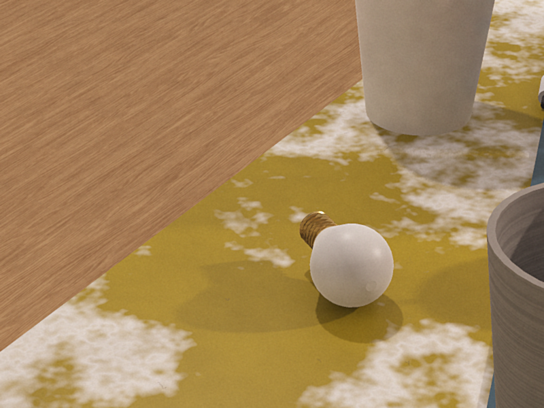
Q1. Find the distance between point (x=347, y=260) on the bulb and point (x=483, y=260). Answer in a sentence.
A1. In the real scene, point (x=347, y=260) on the bulb and point (x=483, y=260) are separated by 9 centimetres, point to point.

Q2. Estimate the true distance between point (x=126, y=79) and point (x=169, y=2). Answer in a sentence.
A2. Taking depth into account, point (x=126, y=79) and point (x=169, y=2) are 42.1 centimetres apart.

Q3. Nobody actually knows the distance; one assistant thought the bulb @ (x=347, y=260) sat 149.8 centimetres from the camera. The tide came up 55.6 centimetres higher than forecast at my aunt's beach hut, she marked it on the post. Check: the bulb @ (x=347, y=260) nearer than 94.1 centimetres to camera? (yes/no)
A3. yes

